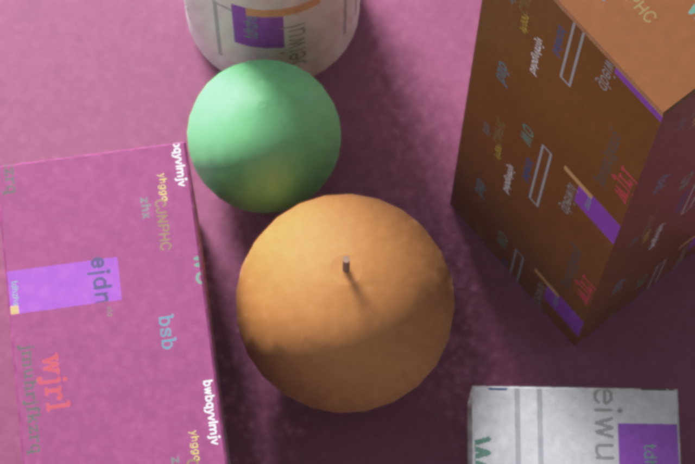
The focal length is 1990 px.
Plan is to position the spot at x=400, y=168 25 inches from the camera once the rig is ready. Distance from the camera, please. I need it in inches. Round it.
approximately 30 inches
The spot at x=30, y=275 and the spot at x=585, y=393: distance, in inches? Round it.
approximately 8 inches
